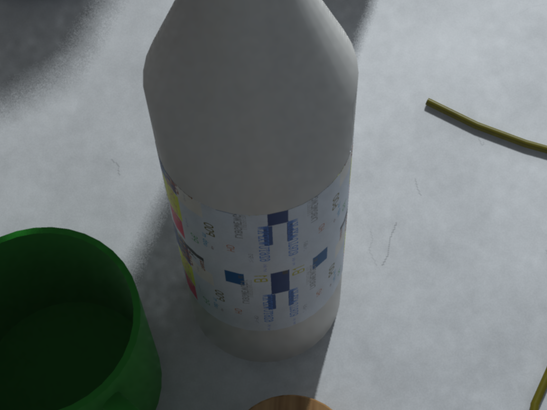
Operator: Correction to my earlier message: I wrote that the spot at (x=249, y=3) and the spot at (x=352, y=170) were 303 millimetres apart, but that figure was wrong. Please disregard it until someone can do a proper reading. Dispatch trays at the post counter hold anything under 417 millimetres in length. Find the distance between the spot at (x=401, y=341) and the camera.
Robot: 520 millimetres
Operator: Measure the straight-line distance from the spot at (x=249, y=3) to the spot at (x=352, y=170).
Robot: 260 millimetres
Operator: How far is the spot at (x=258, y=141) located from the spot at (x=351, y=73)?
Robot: 43 millimetres
